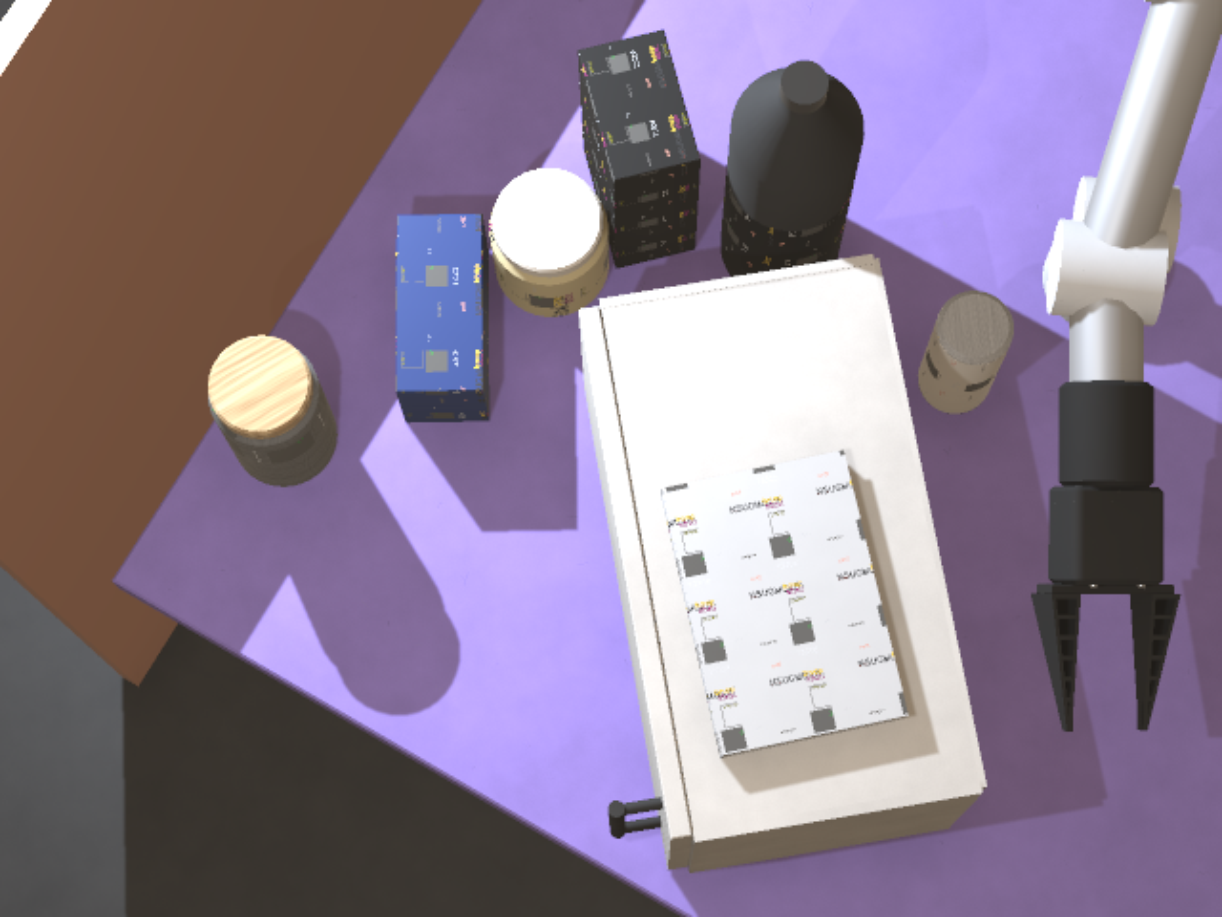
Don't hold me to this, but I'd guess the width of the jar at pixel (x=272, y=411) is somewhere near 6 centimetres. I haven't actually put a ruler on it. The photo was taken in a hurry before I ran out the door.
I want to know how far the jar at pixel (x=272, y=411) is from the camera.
180 centimetres.
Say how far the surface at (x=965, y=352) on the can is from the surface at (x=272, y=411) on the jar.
47 centimetres.
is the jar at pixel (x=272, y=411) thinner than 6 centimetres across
No.
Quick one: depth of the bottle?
172 centimetres.
